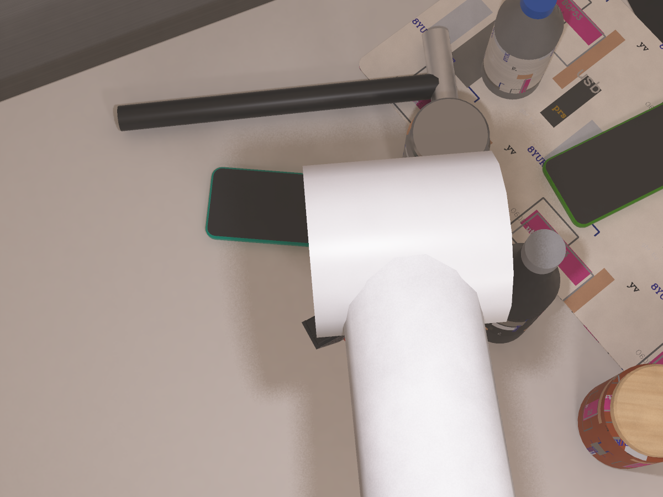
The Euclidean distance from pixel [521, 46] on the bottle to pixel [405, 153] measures 0.142 metres.
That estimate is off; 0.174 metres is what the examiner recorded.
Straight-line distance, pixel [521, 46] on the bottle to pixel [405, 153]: 0.174 metres.
